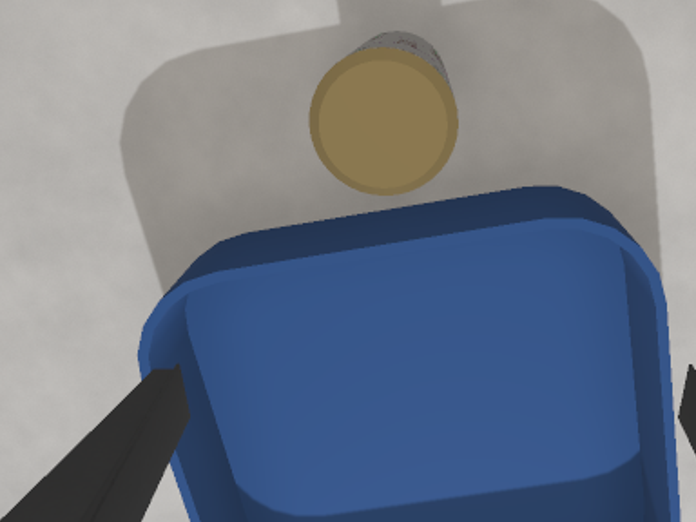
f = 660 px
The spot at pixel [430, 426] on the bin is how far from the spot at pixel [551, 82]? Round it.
~0.23 m

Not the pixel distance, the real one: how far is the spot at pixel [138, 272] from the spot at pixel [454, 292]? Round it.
Roughly 0.19 m in a straight line.

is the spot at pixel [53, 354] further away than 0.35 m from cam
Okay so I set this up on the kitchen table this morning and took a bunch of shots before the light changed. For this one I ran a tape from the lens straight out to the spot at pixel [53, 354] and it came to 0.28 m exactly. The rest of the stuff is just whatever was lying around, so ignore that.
no

